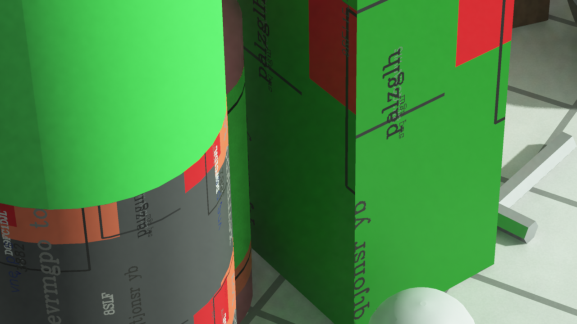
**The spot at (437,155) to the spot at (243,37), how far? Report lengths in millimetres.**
79 millimetres

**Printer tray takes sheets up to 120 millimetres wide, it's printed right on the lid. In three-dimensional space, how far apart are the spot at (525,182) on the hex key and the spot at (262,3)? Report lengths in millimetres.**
157 millimetres

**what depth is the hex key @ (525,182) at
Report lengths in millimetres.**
726 millimetres

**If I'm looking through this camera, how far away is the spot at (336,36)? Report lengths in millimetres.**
593 millimetres

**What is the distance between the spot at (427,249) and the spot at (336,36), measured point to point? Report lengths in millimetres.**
109 millimetres

